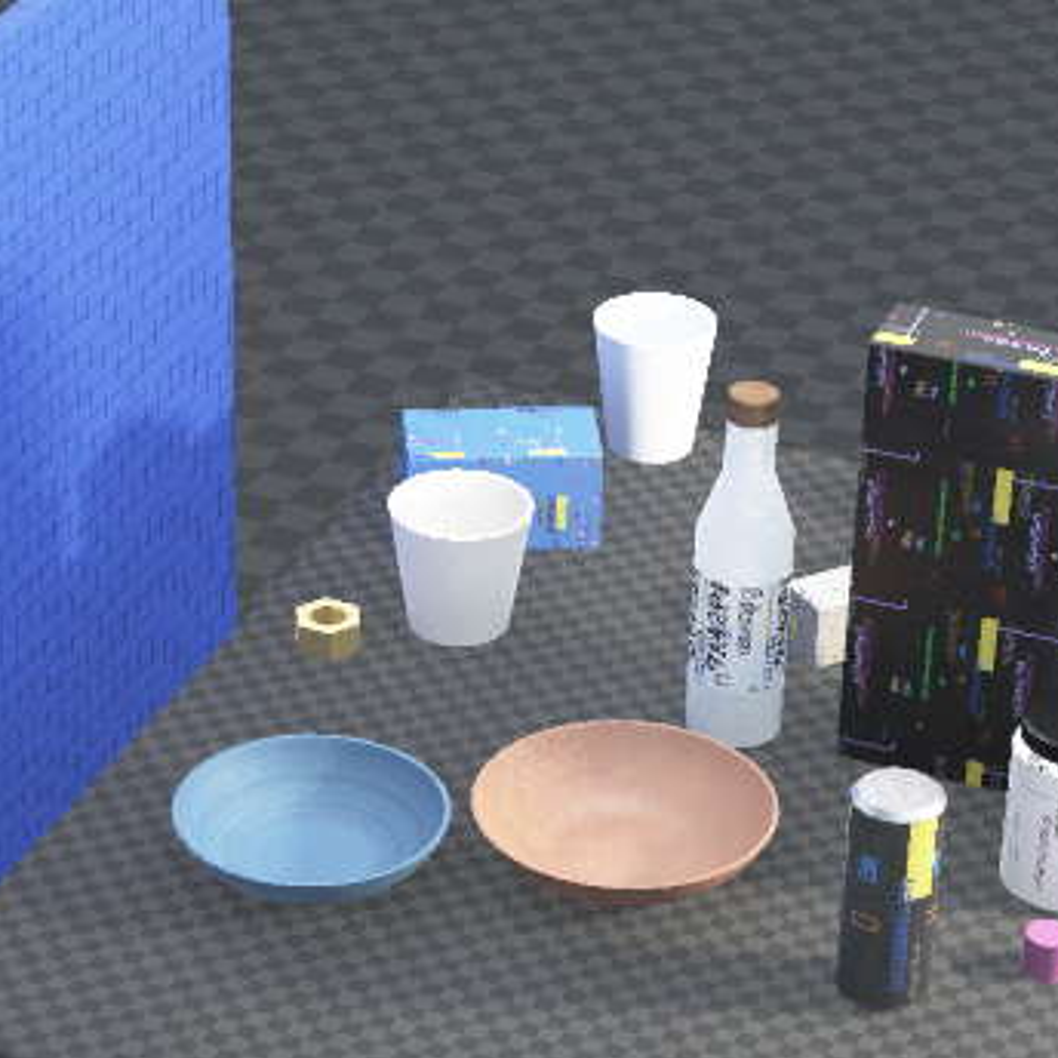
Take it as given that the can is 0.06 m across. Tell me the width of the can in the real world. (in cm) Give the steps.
Actual size ≈ 6.0 cm (from the question)
So the width is 6.0 cm.
